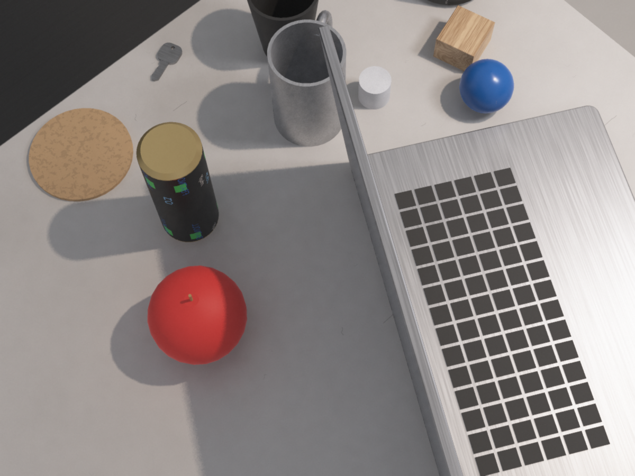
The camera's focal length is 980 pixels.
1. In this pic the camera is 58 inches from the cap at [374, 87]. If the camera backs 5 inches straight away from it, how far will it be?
63 inches
